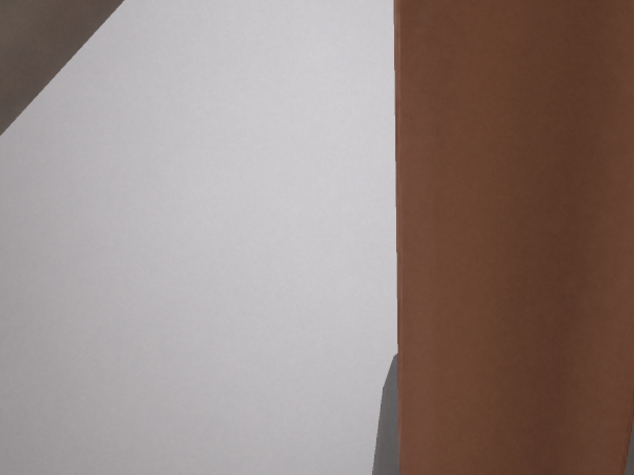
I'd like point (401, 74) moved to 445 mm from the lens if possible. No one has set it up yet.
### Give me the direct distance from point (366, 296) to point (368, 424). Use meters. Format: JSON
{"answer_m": 0.079}

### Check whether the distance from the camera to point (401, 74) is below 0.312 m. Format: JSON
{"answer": false}

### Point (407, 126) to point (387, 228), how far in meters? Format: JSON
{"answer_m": 0.475}

